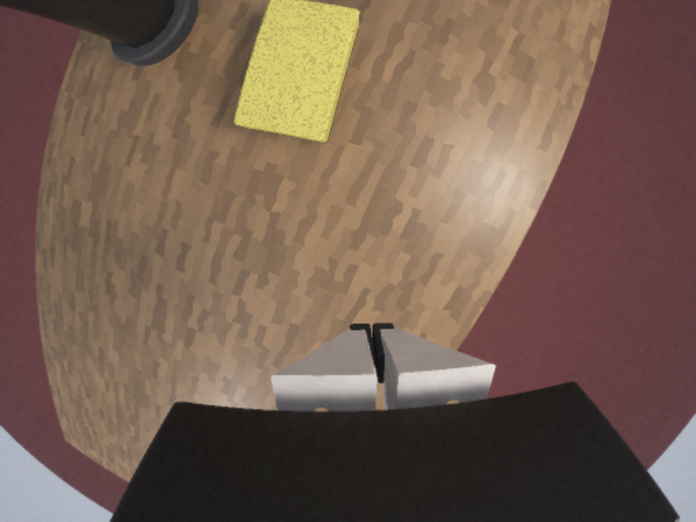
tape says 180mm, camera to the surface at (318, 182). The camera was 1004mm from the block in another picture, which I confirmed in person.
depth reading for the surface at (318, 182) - 180mm
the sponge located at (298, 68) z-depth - 136mm
